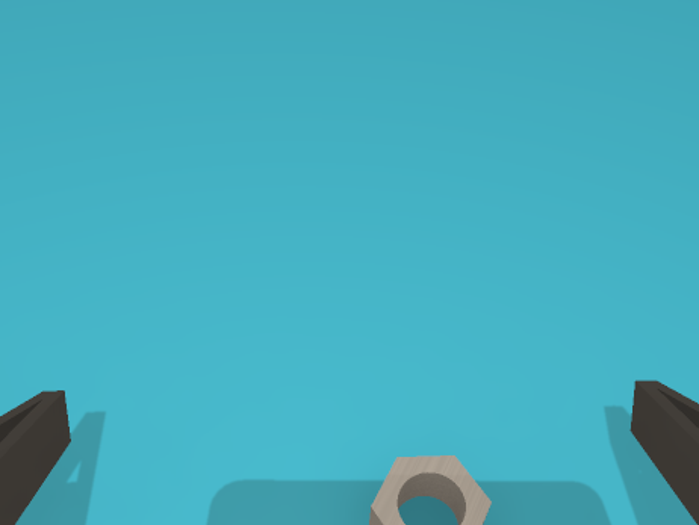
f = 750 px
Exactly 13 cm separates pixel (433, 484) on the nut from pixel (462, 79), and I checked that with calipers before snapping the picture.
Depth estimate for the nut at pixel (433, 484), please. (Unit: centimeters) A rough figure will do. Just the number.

13

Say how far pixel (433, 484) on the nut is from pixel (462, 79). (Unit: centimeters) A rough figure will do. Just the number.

13

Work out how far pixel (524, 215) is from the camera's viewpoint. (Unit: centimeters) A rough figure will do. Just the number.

18

